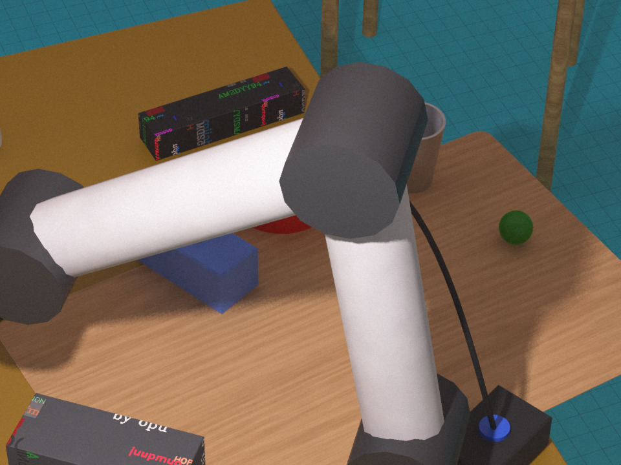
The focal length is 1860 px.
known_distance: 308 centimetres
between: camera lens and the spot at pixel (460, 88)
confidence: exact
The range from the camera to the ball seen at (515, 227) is 180 centimetres.
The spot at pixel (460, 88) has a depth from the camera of 308 centimetres.
